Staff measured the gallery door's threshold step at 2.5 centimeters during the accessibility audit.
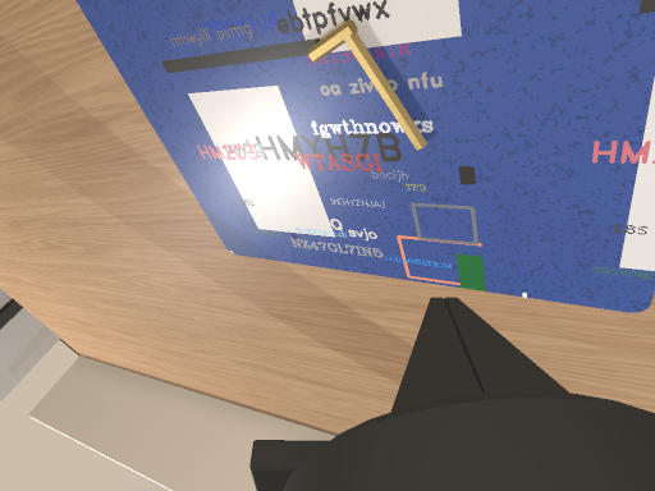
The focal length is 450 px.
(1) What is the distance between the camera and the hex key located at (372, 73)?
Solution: Roughly 26.7 centimeters.
